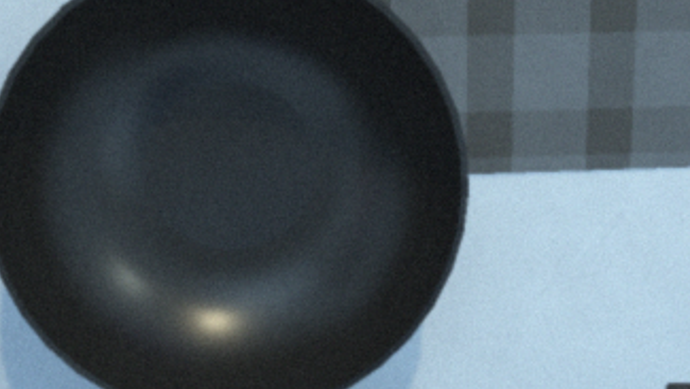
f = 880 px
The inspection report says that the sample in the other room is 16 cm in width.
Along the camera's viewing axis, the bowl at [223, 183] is 40.1 cm out.
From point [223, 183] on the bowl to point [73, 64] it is 8.7 cm.
